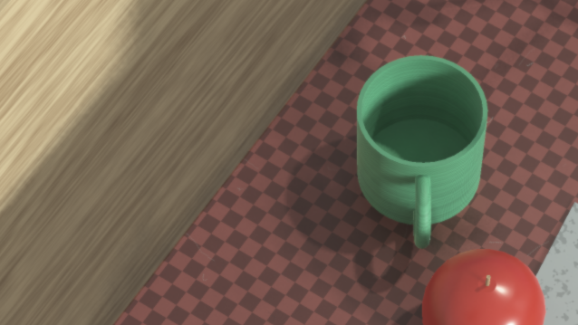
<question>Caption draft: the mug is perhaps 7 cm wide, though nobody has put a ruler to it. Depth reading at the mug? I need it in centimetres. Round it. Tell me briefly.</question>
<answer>Somewhere near 115 cm.</answer>
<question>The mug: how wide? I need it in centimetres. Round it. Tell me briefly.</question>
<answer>8 cm, roughly.</answer>
